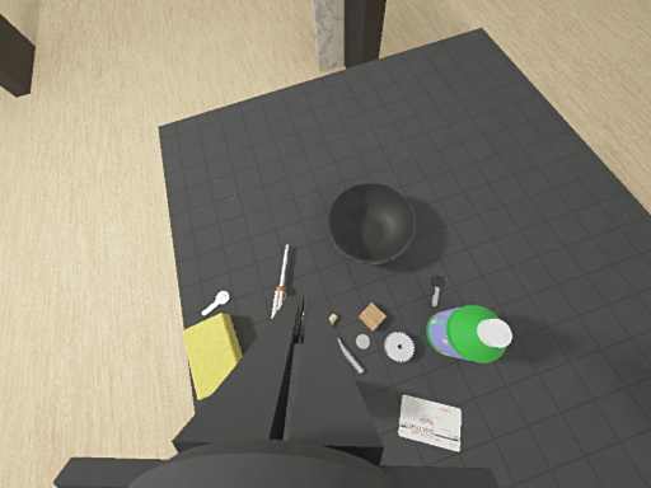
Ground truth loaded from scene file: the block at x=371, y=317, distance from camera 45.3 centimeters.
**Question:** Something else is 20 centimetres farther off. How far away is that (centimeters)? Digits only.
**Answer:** 65.3

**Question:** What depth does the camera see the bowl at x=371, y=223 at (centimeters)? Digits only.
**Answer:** 53.1

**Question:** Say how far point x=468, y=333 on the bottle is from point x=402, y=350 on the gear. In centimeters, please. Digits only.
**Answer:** 12.8

